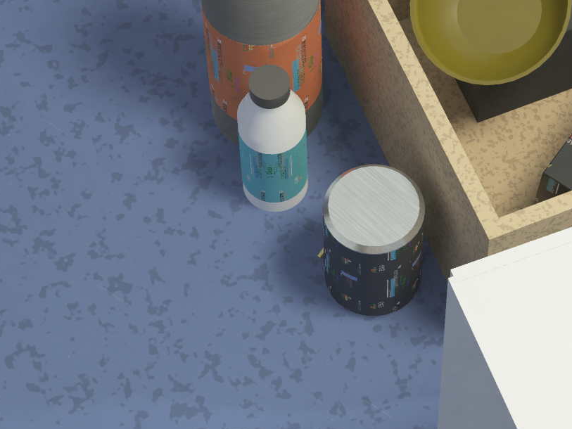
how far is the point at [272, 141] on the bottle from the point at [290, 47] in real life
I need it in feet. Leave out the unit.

0.2

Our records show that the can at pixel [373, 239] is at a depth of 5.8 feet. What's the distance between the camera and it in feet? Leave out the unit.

5.8

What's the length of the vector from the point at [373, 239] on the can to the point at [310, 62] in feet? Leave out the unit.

0.5

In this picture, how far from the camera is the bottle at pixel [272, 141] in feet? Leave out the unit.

5.9

